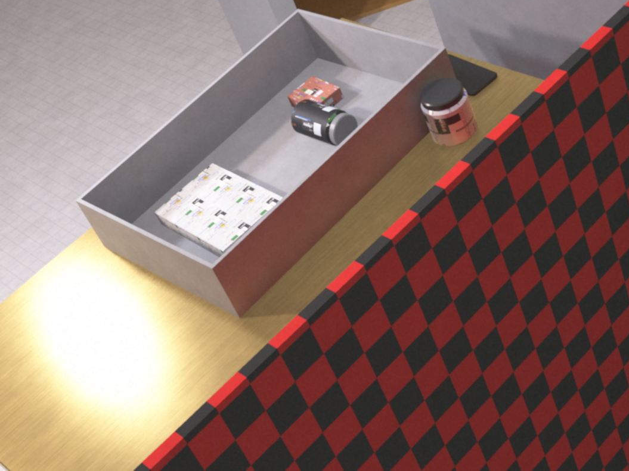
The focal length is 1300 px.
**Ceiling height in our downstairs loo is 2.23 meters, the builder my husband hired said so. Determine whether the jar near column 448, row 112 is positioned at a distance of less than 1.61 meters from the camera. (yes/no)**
no

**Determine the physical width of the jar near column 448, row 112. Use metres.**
0.08 meters

